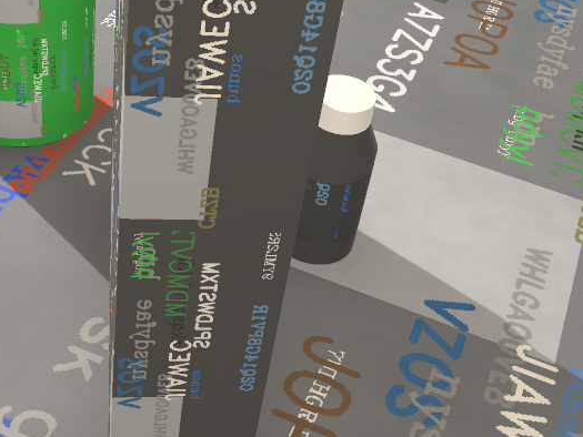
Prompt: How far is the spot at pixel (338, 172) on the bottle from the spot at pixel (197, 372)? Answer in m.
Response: It's about 0.158 meters.

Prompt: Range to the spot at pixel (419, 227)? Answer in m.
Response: Roughly 0.549 meters from the viewpoint.

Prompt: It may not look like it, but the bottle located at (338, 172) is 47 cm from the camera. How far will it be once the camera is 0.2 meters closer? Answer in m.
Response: It works out to 0.27 meters.

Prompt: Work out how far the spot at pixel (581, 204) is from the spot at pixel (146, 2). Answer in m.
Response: I get 0.394 meters.

